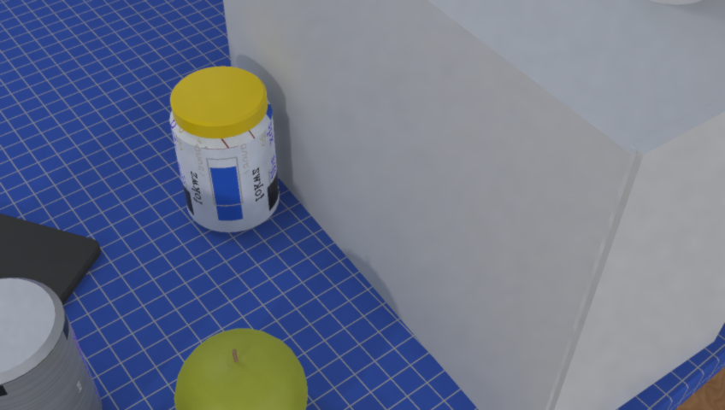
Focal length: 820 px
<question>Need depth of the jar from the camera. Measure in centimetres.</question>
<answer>57.7</answer>
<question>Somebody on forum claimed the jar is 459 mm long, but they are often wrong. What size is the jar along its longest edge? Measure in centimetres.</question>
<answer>12.6</answer>
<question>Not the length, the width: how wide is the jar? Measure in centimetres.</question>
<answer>7.2</answer>
